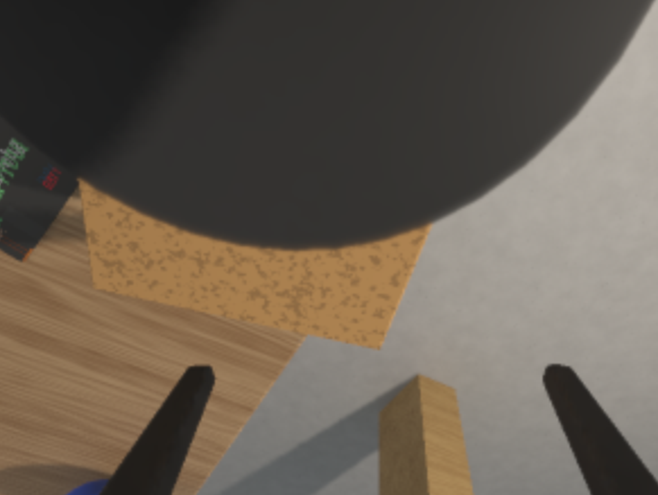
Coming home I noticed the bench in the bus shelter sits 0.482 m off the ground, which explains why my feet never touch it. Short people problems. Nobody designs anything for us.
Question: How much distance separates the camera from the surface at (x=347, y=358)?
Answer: 1.463 m

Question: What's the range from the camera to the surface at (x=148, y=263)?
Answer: 0.113 m

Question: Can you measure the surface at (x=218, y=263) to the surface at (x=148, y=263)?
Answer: 0.019 m

